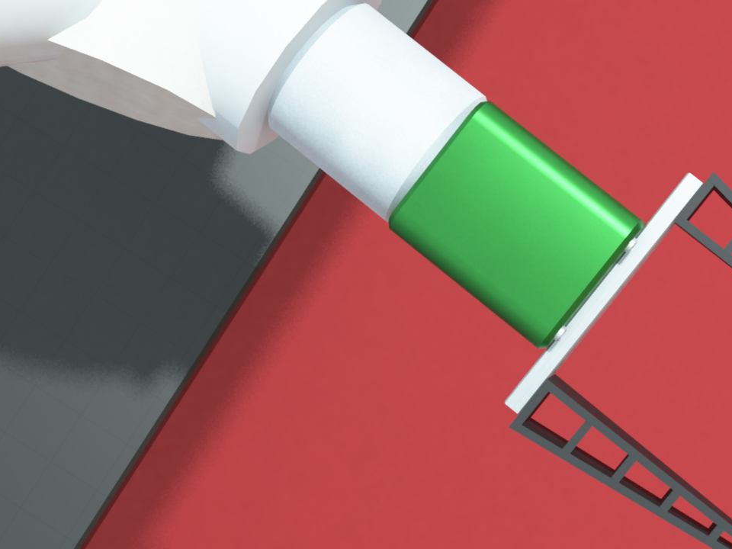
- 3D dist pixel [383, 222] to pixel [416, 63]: 86.5 cm
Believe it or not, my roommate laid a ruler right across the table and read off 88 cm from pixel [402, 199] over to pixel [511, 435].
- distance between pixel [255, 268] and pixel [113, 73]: 25.9 cm
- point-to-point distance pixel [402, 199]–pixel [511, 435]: 88 cm
